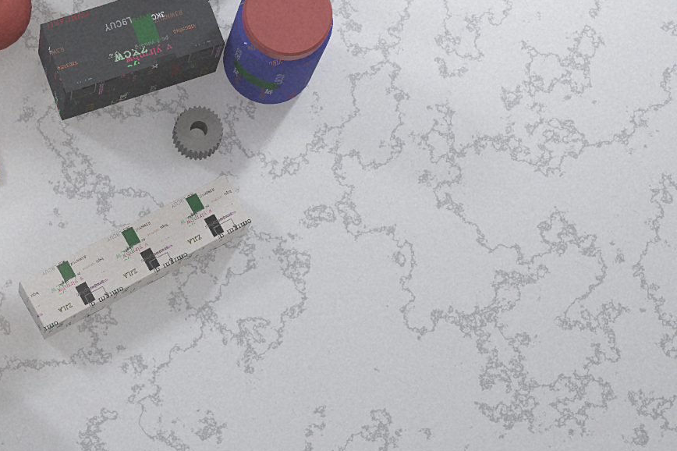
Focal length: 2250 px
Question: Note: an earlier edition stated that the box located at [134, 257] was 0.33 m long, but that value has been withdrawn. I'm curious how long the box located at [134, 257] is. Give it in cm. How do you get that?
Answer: Distance ~ 179.2 cm
Edge pixels: (29, 311), (239, 200)
Apparent size = sqrt((239 - 29)**2 + (311 - 200)**2) = 238 px
Actual size = distance * apparent size / focal length = 179.2 * 238 / 2250 = 19.0 cm
